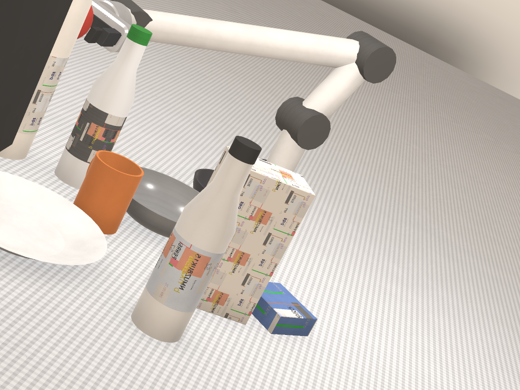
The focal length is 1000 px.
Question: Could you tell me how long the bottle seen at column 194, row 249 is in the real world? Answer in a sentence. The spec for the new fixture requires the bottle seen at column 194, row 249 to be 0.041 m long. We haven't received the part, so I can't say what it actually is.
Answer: I'd put the bottle seen at column 194, row 249 at 0.236 m.

